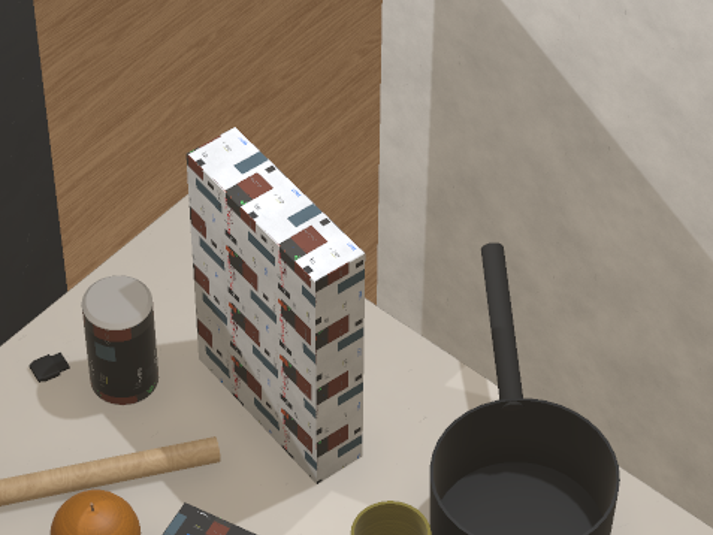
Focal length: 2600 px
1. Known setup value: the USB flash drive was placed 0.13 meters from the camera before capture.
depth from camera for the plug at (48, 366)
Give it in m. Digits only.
2.52
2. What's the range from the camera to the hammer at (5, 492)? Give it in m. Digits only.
2.4
